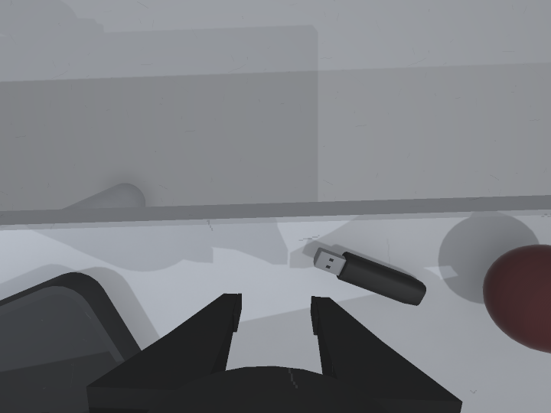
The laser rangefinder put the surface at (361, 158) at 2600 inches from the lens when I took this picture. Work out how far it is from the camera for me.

2600 inches can't be right. It looks like about 31.8 inches.

